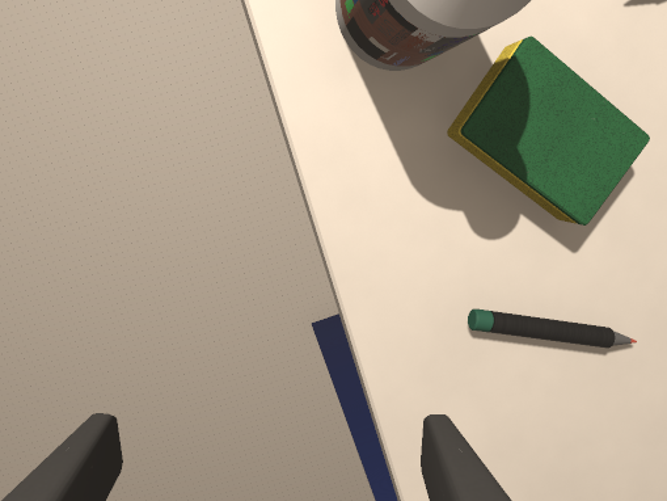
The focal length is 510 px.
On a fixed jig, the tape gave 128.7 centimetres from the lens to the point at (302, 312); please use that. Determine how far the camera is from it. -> 128.7 centimetres.
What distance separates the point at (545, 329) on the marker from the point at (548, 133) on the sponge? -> 11.9 centimetres.
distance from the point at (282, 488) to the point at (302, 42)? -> 133.6 centimetres.
